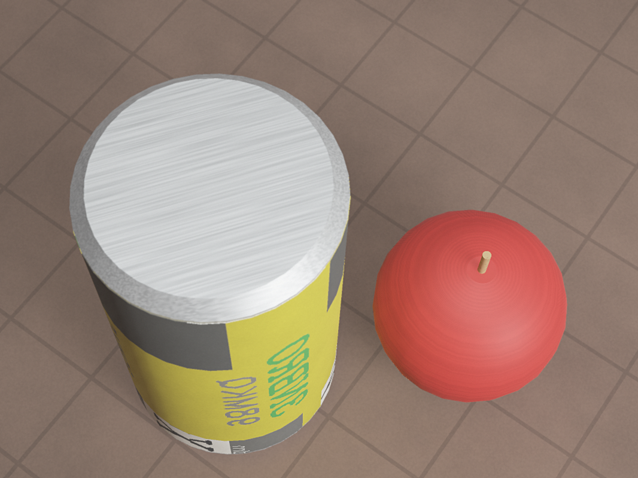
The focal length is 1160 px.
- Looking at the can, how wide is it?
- 6.5 cm
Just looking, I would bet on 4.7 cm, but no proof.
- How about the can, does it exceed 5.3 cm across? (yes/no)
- yes
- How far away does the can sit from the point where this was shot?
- 26.1 cm
